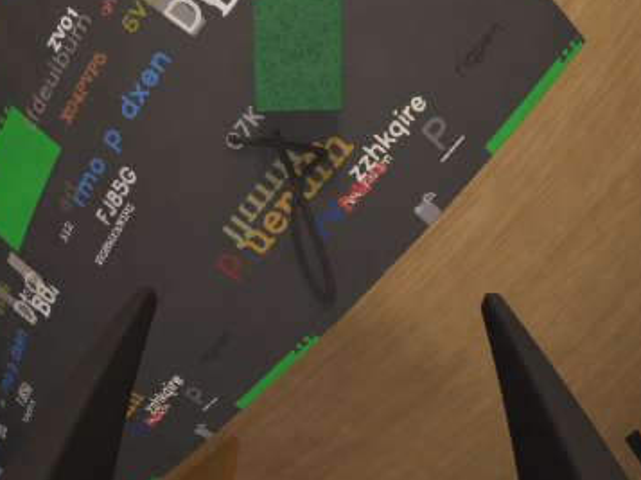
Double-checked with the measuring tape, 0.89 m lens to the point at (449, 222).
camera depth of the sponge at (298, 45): 0.231 m
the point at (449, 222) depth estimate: 0.89 m
